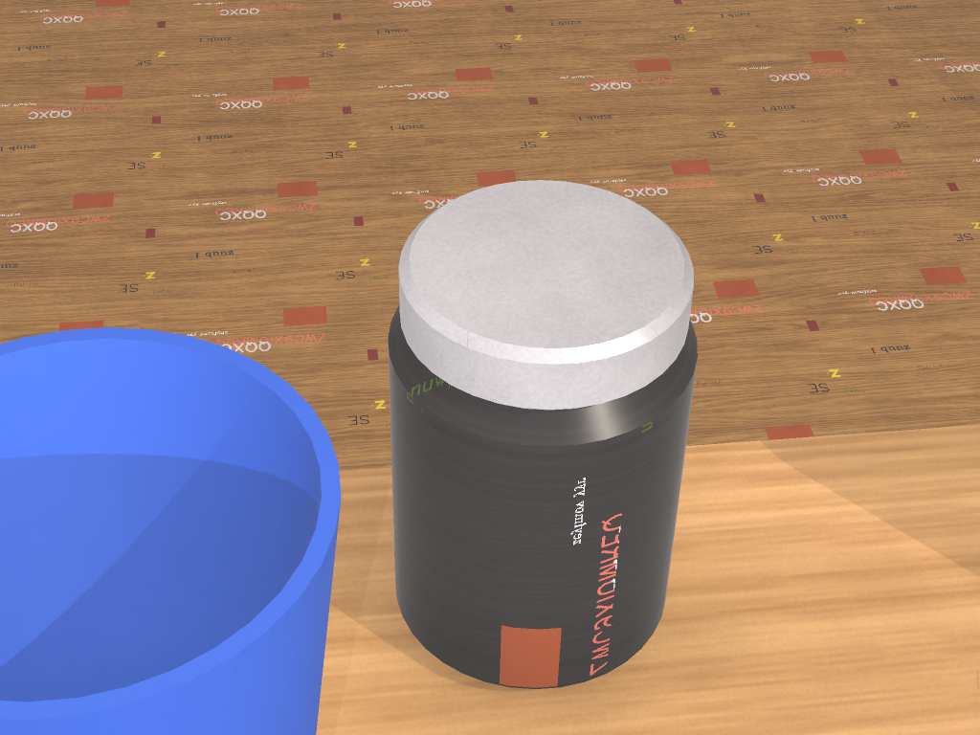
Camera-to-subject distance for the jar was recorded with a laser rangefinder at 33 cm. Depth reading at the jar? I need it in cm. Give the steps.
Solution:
Depth ≈ 33.0 cm (given)
There's nothing to calculate: the depth is 33.0 cm.
